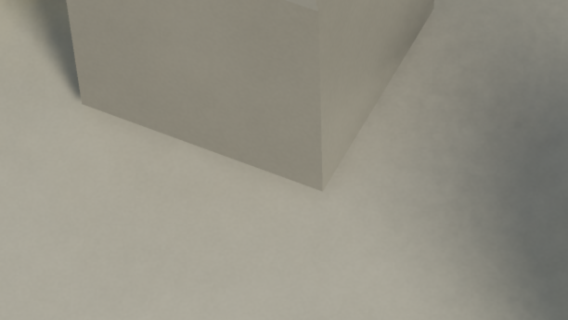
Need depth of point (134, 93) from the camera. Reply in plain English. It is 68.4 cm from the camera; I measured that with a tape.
68.4 cm from the camera.
